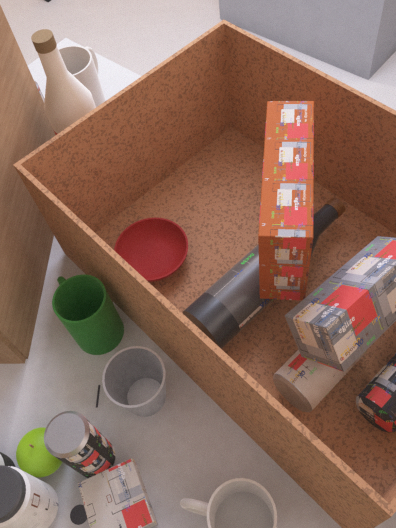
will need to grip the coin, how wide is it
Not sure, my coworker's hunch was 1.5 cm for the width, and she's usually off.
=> 2 cm
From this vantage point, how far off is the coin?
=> 68.2 cm
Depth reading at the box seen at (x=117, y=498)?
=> 66 cm
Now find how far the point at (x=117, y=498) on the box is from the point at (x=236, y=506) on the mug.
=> 14.8 cm
